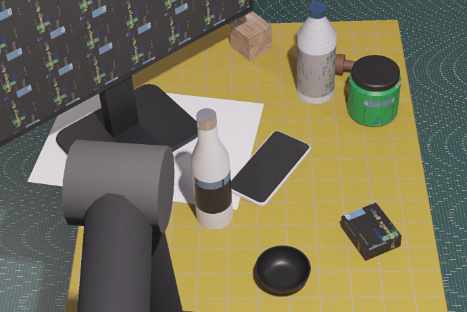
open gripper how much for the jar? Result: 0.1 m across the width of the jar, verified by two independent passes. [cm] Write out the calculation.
Real size = 10.0 cm (your figure)
So the width is 10.0 cm.
